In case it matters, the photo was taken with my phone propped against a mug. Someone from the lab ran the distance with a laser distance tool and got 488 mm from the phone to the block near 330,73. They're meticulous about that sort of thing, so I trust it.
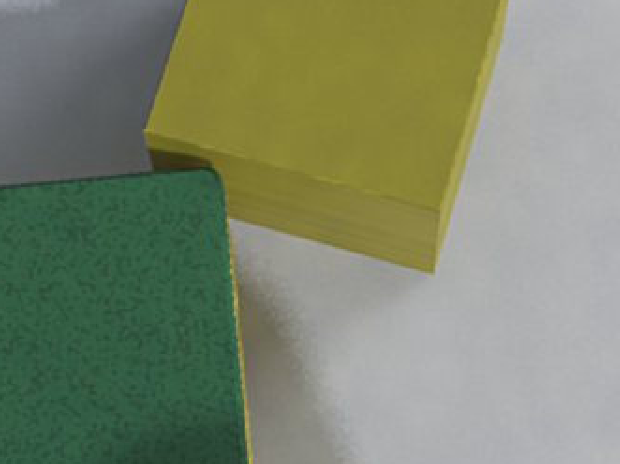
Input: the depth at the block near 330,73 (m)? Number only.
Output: 0.488
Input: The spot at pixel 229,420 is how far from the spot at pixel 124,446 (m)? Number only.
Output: 0.02
